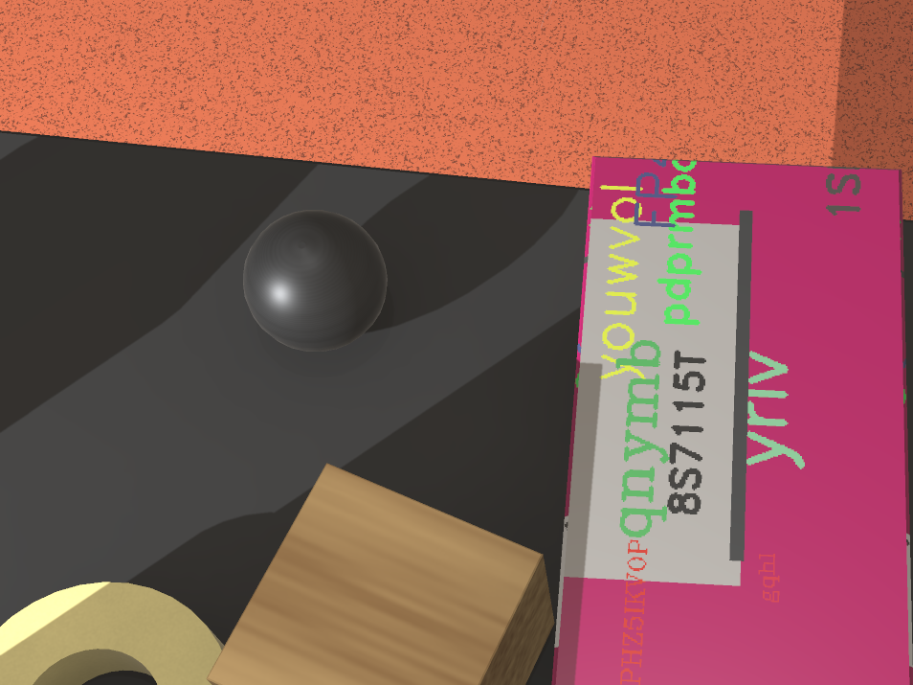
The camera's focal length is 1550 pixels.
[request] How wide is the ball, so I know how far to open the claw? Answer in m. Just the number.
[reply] 0.035
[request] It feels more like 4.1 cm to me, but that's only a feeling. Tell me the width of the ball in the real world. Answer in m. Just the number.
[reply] 0.035
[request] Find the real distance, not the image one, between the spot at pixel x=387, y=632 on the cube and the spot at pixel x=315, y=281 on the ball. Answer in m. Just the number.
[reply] 0.097
